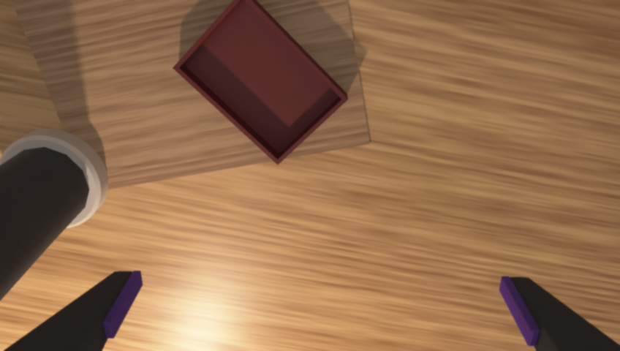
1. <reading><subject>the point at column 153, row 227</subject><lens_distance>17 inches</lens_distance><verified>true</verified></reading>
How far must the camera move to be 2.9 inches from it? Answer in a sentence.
Going by the figure you gave, it's 14.1 inches.
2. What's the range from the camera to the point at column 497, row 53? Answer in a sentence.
Seen from the camera, the point at column 497, row 53 lies at a depth of 14.5 inches.
